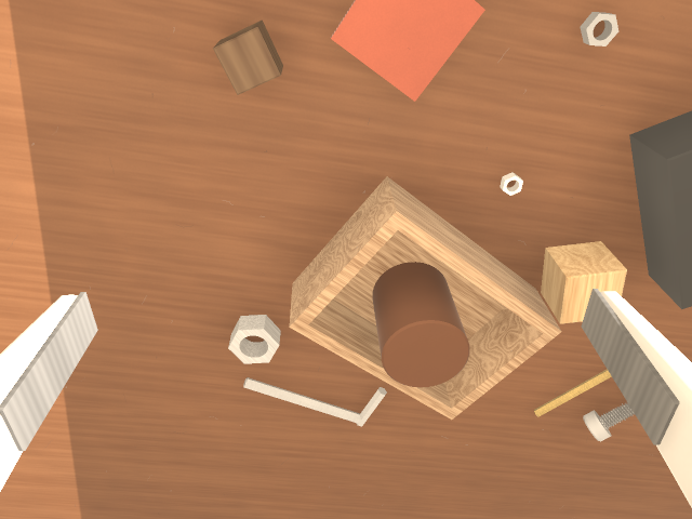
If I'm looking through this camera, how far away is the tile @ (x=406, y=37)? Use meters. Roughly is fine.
0.23m
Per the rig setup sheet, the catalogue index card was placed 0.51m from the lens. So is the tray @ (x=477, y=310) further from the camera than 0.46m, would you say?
no
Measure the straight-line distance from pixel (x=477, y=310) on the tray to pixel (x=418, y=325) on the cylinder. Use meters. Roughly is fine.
0.08m
